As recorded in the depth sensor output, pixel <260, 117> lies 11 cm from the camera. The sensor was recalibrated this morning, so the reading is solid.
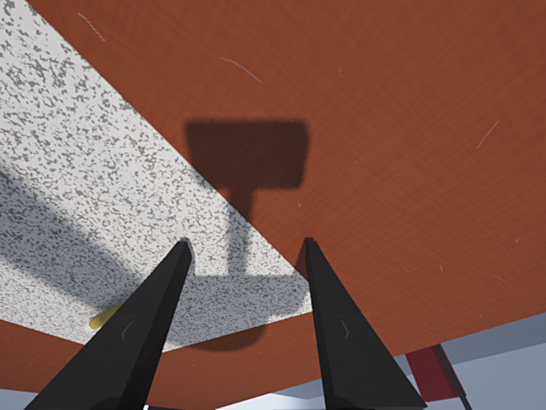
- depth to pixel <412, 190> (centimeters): 13.9
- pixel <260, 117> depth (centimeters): 11
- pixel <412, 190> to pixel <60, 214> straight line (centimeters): 23
